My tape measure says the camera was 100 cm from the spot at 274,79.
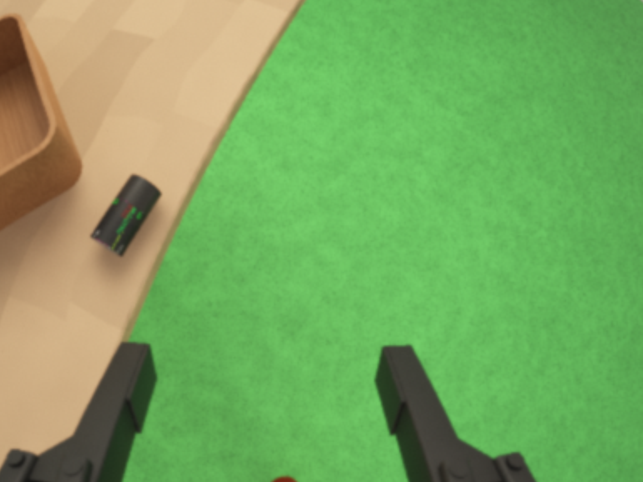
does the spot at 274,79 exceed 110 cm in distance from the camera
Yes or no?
No.
